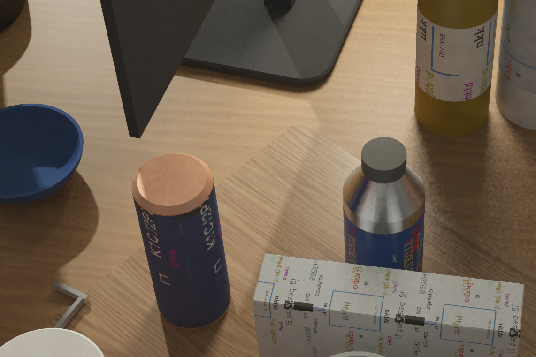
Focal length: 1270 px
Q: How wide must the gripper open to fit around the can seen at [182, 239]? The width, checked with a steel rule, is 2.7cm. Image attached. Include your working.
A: Real span ≈ 2.7 cm (given)
So the width is 2.7 cm.
